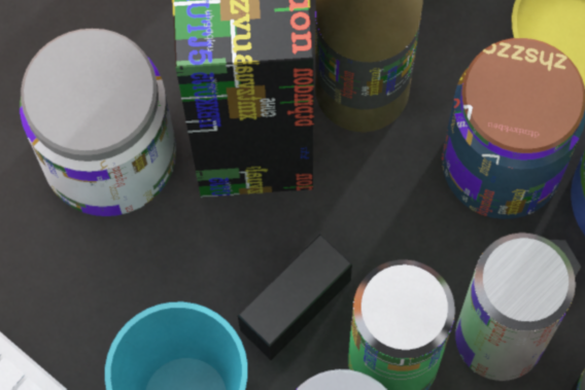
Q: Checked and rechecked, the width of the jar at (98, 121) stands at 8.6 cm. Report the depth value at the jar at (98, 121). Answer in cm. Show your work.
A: True span: about 8.6 cm (given)
Edges: (29, 139), (167, 105)
Span in pixels = sqrt((167 - 29)^2 + (139 - 105)^2) = 142 px
Focal length: about 1700 px
Distance from the camera = focal length * true span / span in pixels = 1700 * 8.6 / 142 = 103.0 cm
